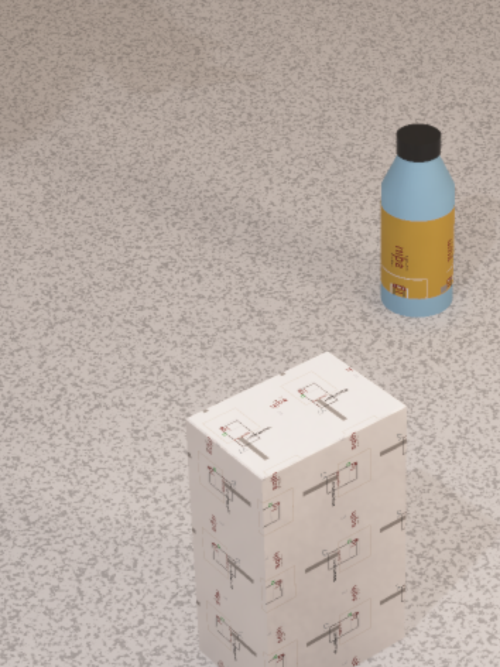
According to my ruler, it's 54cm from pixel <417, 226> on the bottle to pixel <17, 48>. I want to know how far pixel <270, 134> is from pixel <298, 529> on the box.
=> 62.9cm.
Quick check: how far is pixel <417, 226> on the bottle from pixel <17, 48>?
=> 54cm.
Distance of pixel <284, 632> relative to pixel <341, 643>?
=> 4.8cm.
